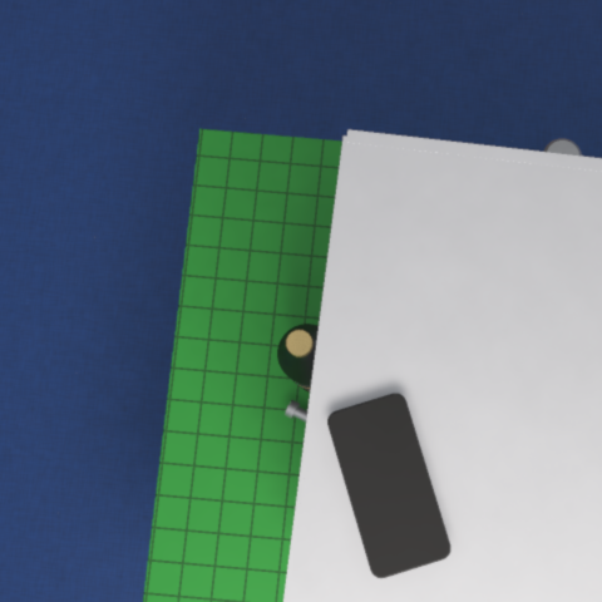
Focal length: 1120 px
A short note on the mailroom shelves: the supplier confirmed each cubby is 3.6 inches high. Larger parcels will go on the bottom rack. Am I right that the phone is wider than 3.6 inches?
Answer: No.
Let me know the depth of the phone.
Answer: Approximately 37.8 inches.
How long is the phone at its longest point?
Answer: 5.8 inches, roughly.
